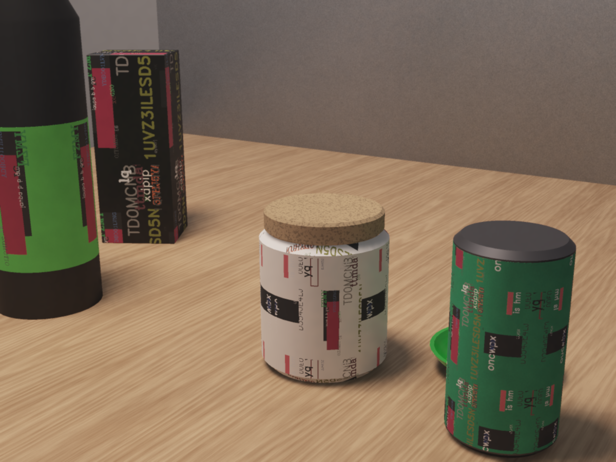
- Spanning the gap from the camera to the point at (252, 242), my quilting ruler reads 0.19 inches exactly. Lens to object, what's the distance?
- 0.19 inches can't be right. It looks like about 32.7 inches.
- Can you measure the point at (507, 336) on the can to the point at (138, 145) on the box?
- About 19.2 inches
